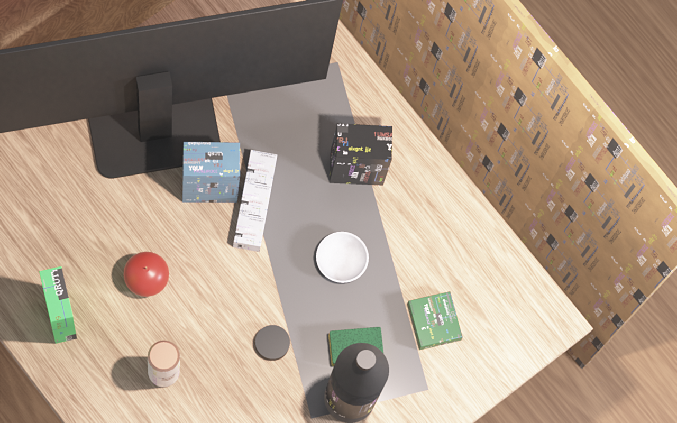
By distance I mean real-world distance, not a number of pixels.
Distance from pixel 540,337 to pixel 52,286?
About 0.85 m, straight-line.
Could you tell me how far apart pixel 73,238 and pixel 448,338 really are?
They're about 0.67 m apart.
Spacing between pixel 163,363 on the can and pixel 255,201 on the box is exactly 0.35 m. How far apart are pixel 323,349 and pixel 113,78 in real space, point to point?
0.59 m
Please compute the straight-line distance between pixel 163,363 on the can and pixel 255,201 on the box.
It's 0.35 m, as stated.
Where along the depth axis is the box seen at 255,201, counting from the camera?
Depth: 3.62 m.
